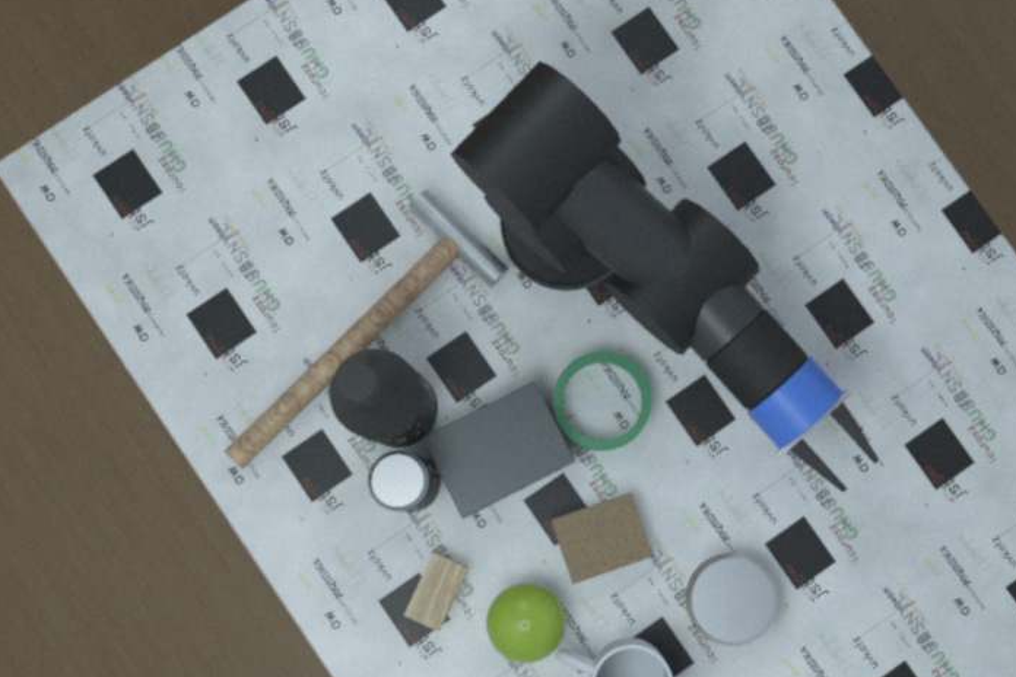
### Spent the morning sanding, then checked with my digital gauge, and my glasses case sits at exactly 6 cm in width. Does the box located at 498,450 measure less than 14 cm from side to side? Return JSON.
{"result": true}

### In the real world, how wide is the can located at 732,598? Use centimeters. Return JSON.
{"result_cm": 8}

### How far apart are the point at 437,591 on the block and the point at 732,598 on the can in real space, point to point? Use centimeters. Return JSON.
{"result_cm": 27}

